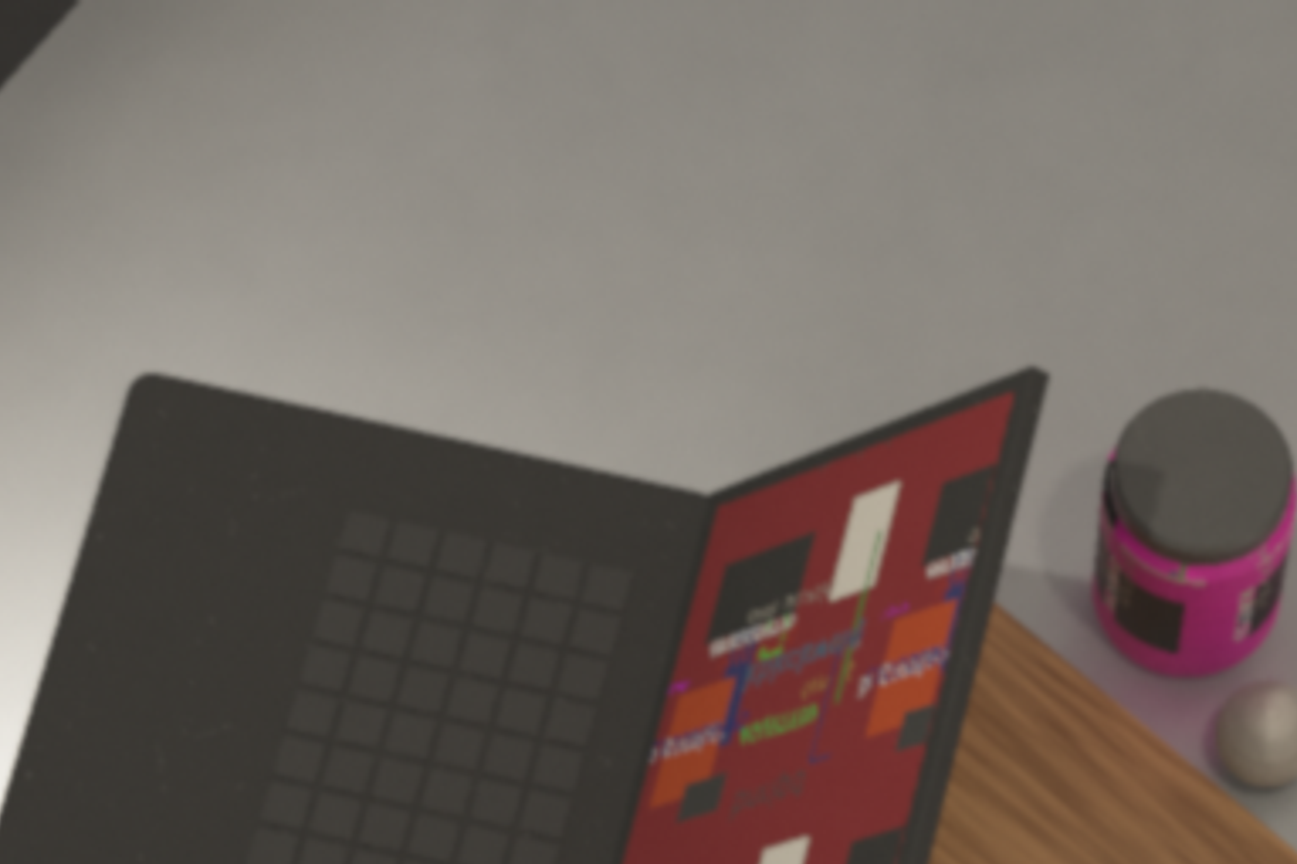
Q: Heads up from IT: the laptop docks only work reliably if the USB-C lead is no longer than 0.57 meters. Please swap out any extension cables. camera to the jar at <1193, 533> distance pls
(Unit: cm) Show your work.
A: True size ≈ 7.1 cm
Edge pixels: (1098, 522), (1290, 543)
Size in pixels = √((1290 − 1098)² + (543 − 522)²) = 193 px
Focal length ≈ 6420 px
Depth = focal length × true size ÷ size in pixels = 6420 × 7.1 ÷ 193 = 236.2 cm
